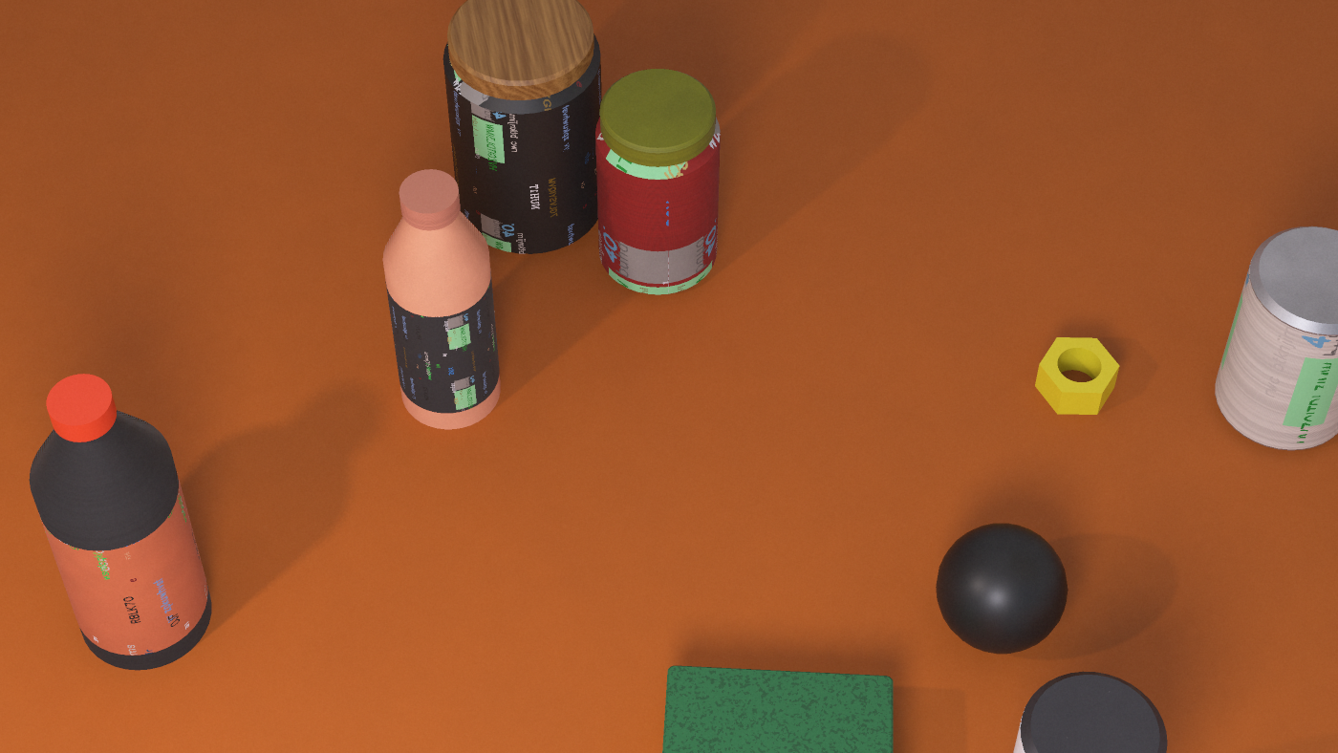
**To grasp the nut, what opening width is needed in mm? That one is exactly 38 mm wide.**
38 mm.

